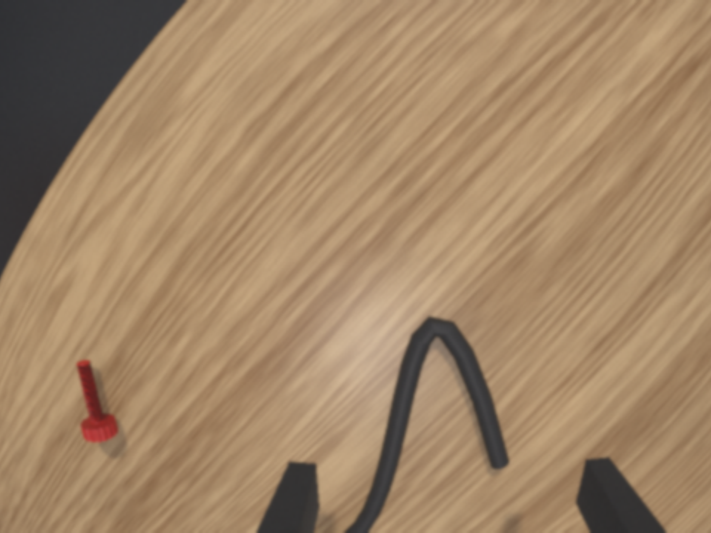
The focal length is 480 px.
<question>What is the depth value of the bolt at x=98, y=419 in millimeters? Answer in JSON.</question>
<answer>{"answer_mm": 155}</answer>
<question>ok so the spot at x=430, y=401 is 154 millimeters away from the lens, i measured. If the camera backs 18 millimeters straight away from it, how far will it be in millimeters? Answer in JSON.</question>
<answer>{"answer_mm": 172}</answer>
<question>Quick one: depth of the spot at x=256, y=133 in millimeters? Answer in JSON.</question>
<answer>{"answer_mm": 143}</answer>
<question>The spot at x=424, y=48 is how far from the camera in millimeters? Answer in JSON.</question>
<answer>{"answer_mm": 136}</answer>
